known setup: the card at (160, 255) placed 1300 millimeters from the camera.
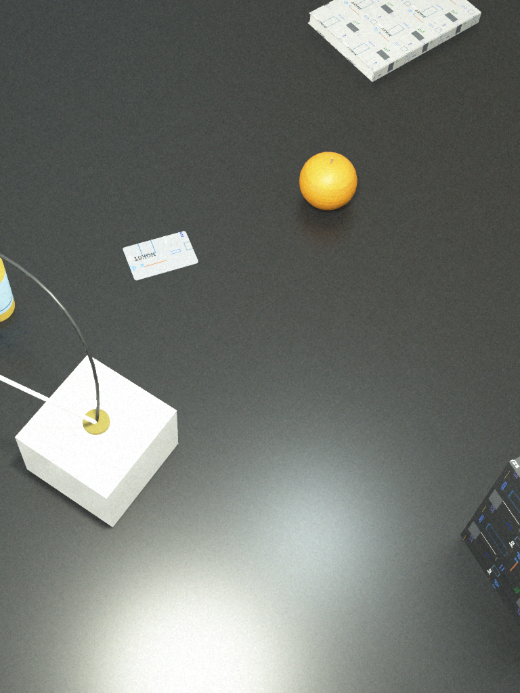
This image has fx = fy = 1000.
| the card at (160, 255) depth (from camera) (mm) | 1300 |
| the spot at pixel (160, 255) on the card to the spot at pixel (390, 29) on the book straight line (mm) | 528 |
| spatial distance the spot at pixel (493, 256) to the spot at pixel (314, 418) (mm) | 347 |
